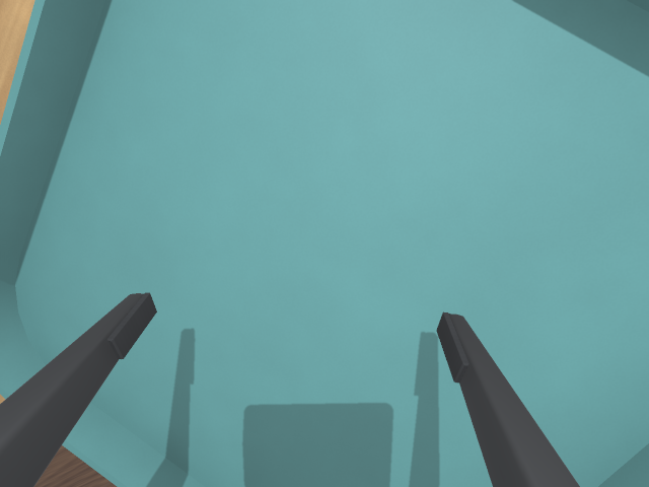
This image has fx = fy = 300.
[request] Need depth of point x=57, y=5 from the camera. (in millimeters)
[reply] It's roughly 105 mm from the lens.
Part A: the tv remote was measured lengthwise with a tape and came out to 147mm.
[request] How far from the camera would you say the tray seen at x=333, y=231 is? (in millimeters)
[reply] Its depth is about 116 mm.
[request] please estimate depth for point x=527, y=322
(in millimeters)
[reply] About 108 mm from the camera.
